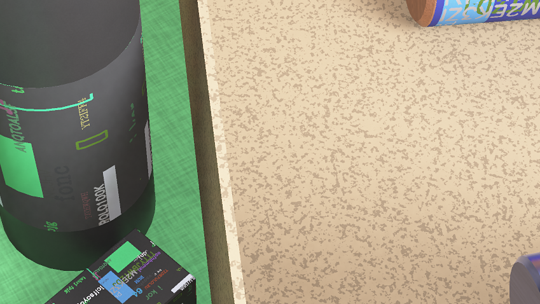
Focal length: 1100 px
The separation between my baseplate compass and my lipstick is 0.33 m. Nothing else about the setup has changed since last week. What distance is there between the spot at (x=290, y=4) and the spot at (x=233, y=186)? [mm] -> It comes to 149 mm.
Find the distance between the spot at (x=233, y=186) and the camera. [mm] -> Close to 628 mm.
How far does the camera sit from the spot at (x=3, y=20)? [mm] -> The spot at (x=3, y=20) sits about 437 mm away.
